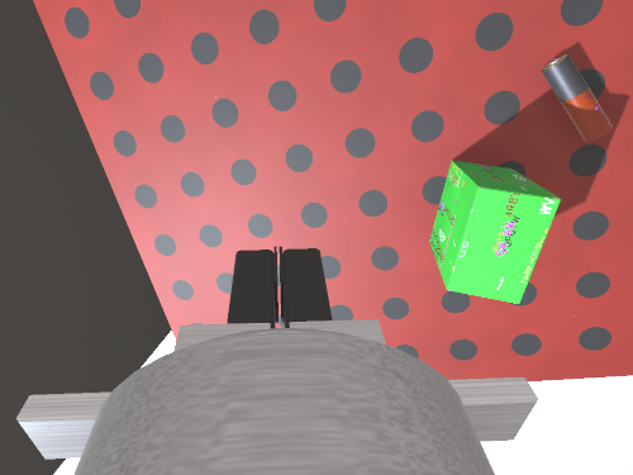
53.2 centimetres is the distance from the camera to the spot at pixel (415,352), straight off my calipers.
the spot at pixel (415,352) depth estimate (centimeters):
53.2
